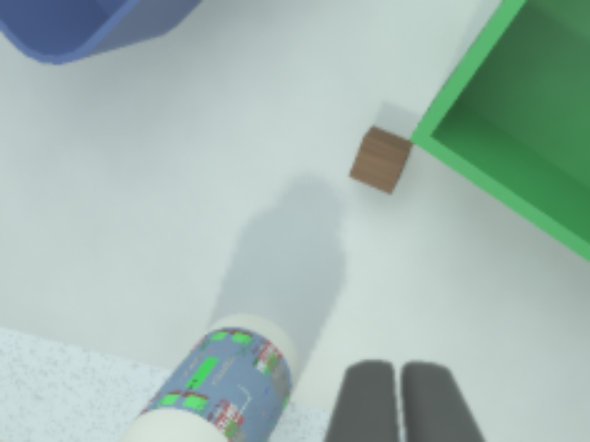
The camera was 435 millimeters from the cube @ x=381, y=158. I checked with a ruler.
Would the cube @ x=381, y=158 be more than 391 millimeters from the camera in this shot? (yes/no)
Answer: Yes
